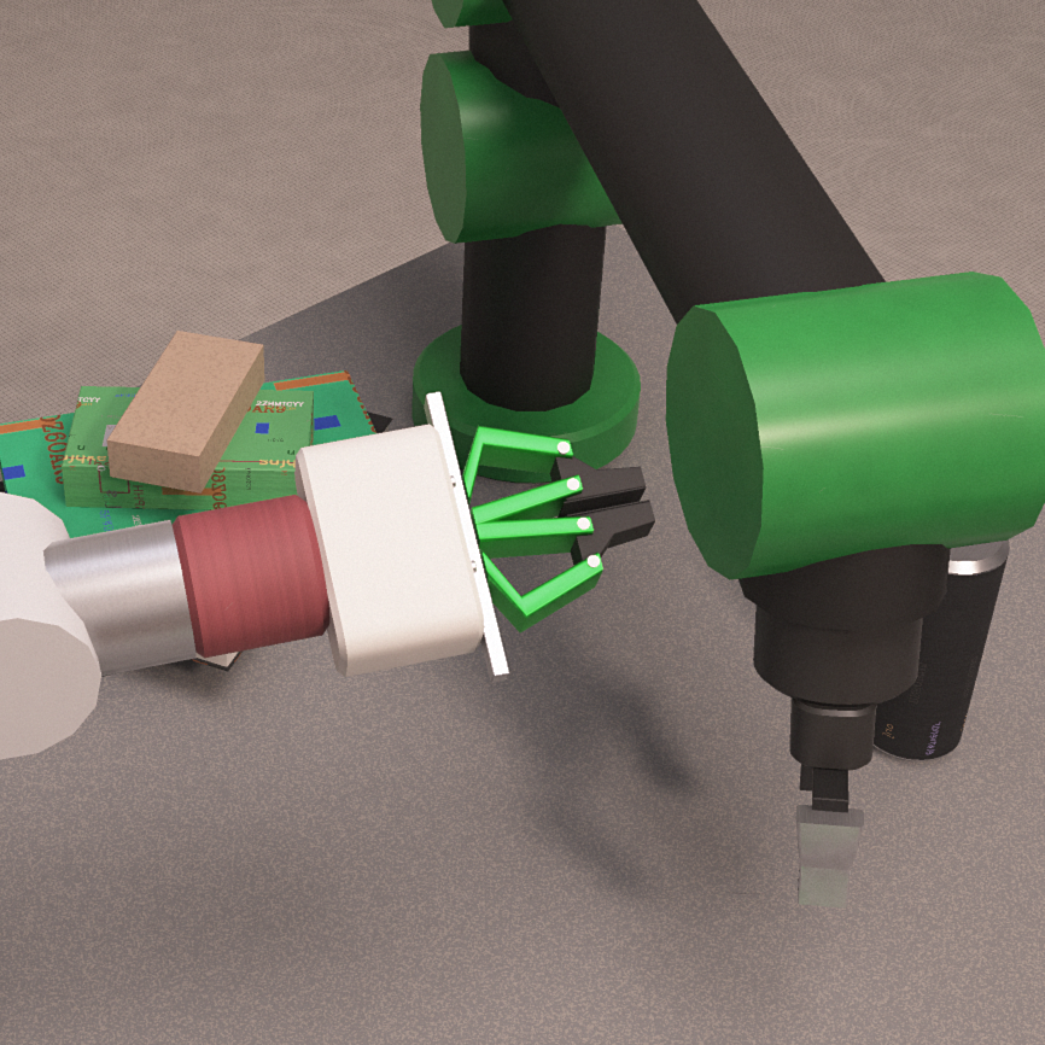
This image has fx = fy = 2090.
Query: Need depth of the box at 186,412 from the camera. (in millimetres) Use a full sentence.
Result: Seen from the camera, the box at 186,412 lies at a depth of 1109 millimetres.
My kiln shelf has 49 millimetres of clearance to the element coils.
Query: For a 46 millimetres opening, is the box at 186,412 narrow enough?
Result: No
